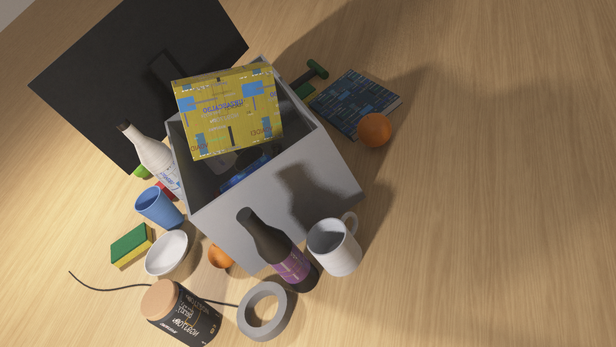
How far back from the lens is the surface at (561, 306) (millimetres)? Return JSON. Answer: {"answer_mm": 642}
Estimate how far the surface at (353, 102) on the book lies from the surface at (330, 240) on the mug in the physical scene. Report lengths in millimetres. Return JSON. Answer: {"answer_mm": 412}
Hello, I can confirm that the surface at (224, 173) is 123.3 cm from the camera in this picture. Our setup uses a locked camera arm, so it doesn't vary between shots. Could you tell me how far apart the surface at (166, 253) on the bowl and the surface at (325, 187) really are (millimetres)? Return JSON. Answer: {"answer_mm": 492}
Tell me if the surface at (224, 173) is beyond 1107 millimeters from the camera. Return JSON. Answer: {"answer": true}
